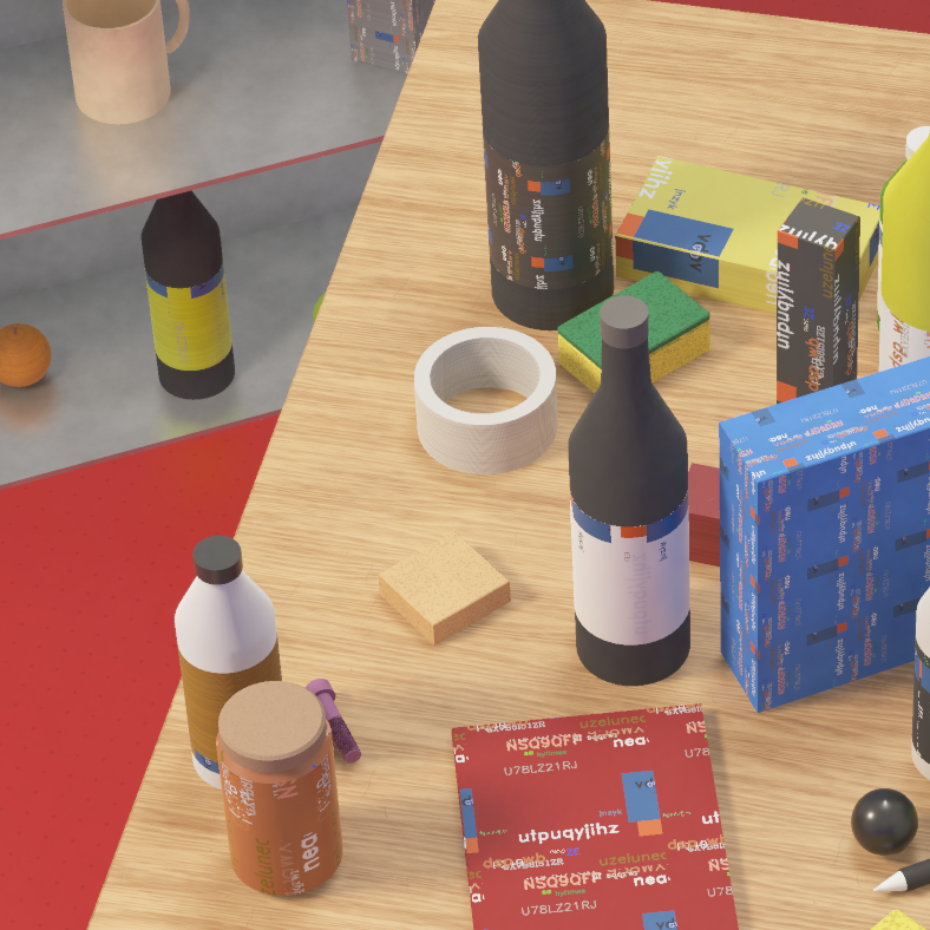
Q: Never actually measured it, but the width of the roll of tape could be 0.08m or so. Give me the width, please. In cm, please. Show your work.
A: Depth ~ 314.8 cm
Edges: (416, 403), (556, 397)
Size in pixels = sqrt((556 - 416)**2 + (403 - 397)**2) = 140 px
Focal length ~ 4600 px
True size = depth * size in pixels / focal length = 314.8 * 140 / 4600 = 9.6 cm
